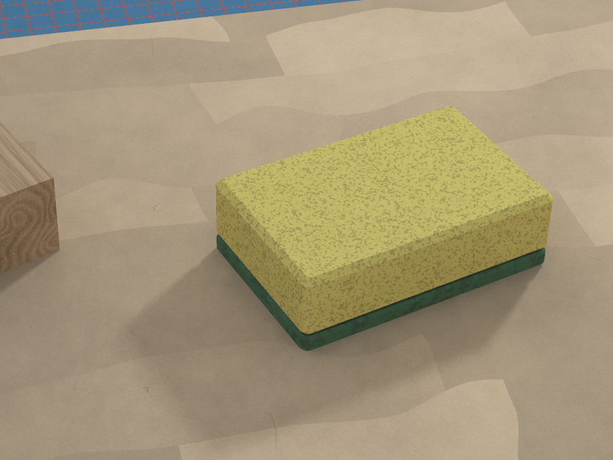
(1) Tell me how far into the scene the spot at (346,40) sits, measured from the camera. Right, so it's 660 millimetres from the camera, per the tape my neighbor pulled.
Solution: 660 millimetres
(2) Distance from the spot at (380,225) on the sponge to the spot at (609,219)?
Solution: 94 millimetres
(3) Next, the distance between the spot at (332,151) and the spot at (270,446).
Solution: 109 millimetres
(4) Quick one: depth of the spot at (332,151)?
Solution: 555 millimetres
